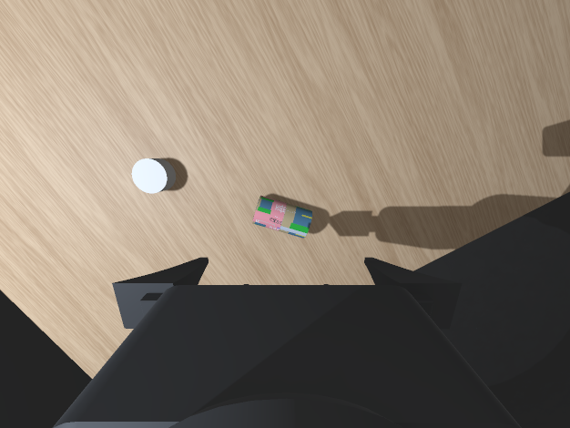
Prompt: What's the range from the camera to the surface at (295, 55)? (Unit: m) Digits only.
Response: 0.232

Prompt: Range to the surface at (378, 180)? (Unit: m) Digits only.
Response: 0.265

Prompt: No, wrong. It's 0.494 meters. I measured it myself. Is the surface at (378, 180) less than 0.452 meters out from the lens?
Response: no

